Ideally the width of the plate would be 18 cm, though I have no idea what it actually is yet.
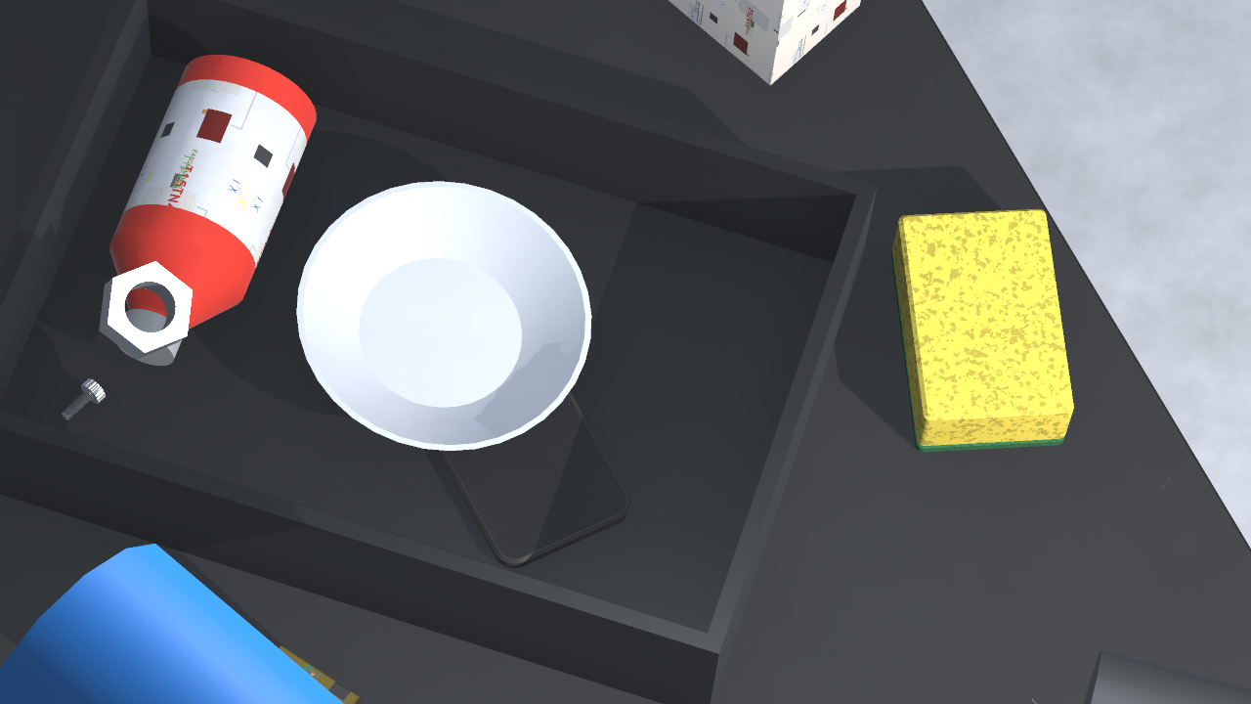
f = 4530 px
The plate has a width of 14 cm.
